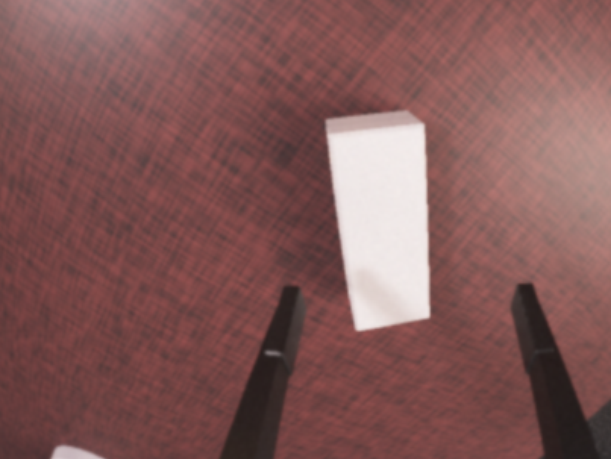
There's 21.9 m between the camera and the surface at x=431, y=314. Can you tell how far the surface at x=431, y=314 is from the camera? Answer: 21.9 m can't be right. It looks like about 21.9 cm.
